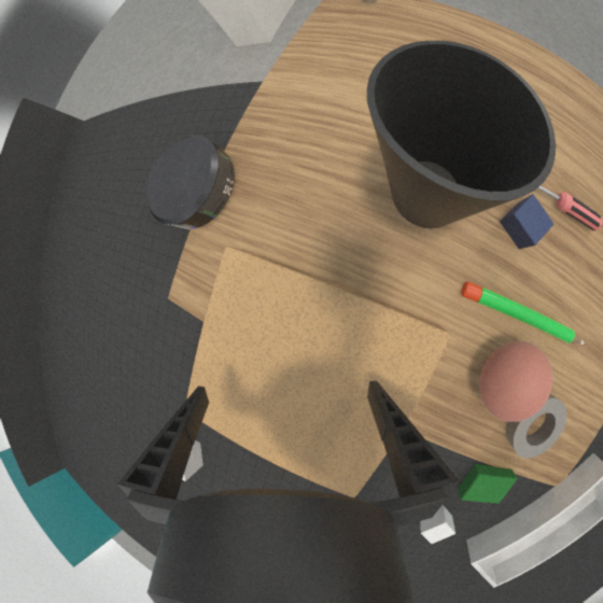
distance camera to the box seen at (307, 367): 0.171 metres.
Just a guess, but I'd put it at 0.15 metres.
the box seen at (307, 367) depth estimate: 0.171 metres.
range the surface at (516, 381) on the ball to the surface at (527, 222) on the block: 0.105 metres.
